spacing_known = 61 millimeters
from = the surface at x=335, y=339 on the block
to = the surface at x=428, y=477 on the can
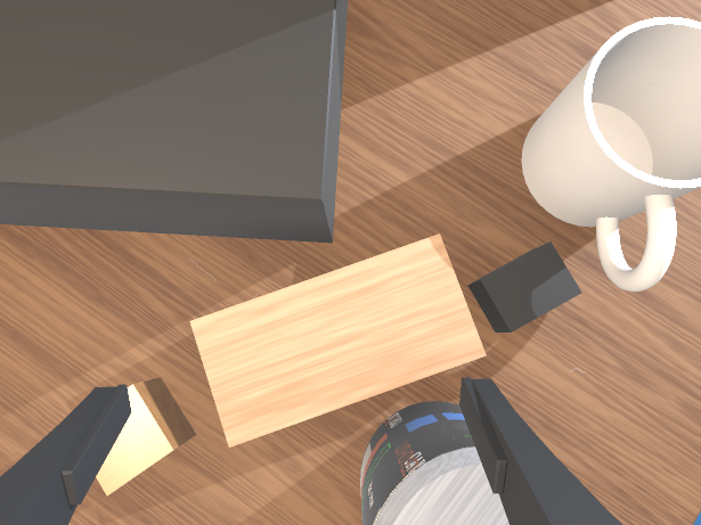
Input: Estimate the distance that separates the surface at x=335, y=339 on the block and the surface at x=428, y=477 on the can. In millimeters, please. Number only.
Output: 61
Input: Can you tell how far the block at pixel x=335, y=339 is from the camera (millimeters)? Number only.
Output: 165
